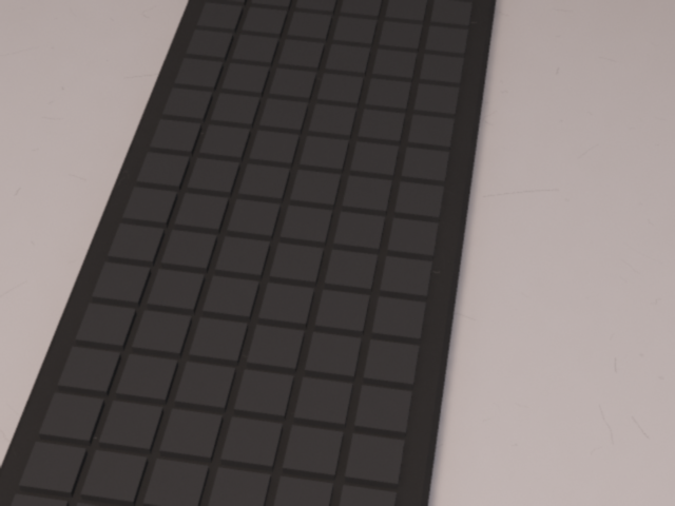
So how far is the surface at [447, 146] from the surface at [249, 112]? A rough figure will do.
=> 8 cm
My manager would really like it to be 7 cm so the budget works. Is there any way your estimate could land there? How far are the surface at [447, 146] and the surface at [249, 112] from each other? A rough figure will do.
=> 8 cm
